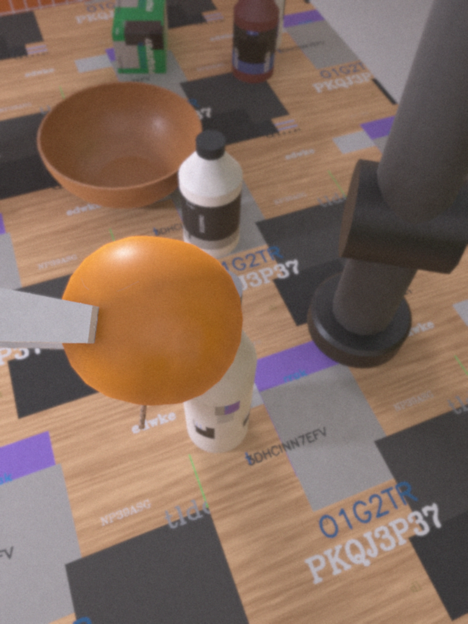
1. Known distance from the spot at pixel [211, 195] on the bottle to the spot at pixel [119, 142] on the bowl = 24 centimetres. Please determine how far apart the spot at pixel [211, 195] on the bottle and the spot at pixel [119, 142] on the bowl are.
24 centimetres
